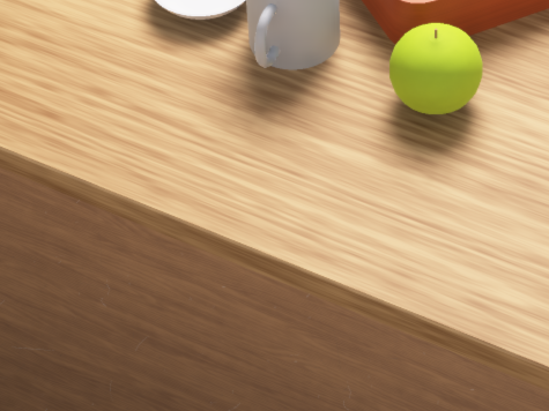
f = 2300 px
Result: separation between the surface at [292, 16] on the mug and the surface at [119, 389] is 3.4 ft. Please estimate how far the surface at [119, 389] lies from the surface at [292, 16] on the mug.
As the crow flies, the surface at [292, 16] on the mug to the surface at [119, 389] is 3.4 ft.
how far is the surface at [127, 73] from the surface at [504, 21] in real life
Between the surface at [504, 21] and the surface at [127, 73], the distance is 1.2 ft.
